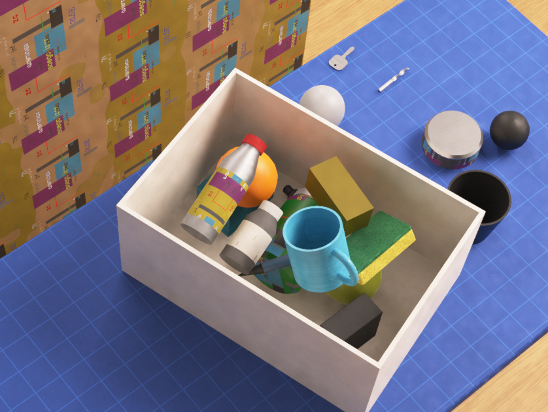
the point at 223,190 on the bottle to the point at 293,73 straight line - 38 cm
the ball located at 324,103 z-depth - 178 cm
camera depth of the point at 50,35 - 199 cm
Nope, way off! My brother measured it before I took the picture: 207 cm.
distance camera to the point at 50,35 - 207 cm
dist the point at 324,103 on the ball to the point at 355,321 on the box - 36 cm
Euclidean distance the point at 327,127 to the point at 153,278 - 31 cm
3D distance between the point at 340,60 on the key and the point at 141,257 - 50 cm
